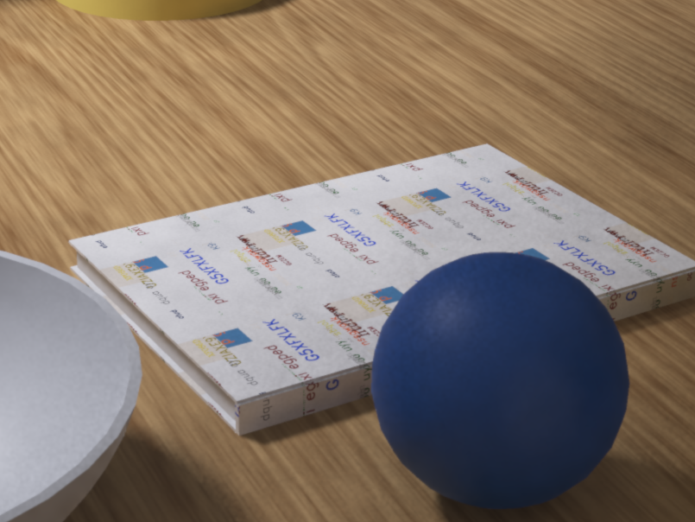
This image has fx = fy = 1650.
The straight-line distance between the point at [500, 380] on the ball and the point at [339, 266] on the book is 15 cm.
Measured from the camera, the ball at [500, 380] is 40 cm away.
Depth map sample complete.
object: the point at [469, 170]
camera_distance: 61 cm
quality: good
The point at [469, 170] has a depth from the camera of 61 cm.
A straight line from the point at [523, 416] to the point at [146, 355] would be 15 cm long.
